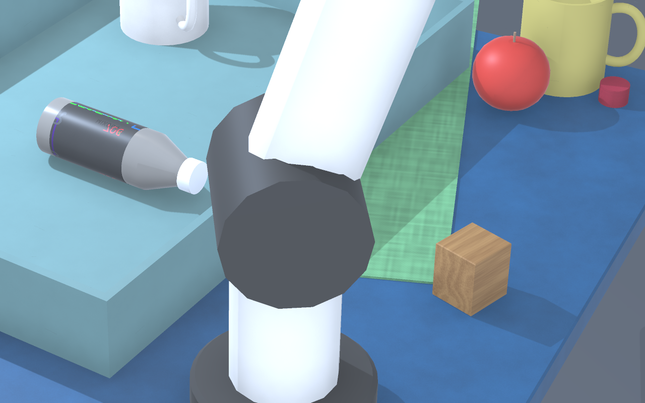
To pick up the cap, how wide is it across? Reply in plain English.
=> 0.1 feet or so.
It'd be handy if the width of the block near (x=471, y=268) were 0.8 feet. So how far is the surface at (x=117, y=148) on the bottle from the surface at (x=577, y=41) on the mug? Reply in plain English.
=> Straight line: 1.5 feet.
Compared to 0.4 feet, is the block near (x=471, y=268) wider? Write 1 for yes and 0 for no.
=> 0
